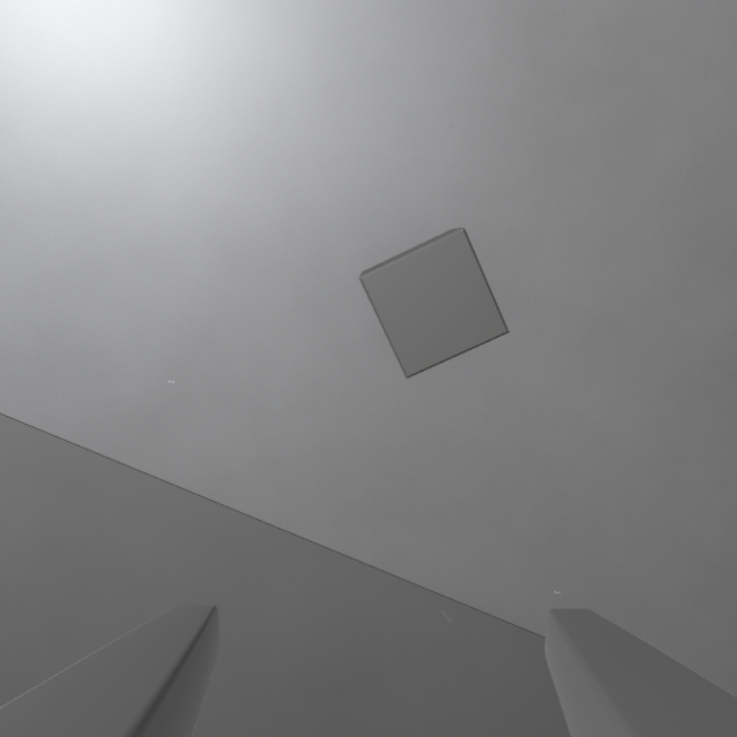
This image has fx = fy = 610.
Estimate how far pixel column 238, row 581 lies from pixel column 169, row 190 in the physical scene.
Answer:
It's about 0.143 meters.
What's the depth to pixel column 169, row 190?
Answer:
Looks like 0.203 meters.
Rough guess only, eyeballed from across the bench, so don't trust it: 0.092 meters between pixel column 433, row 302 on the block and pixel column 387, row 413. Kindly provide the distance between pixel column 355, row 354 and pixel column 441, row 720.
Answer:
~0.151 meters
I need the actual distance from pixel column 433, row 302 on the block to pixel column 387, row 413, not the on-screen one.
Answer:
Roughly 0.056 meters.
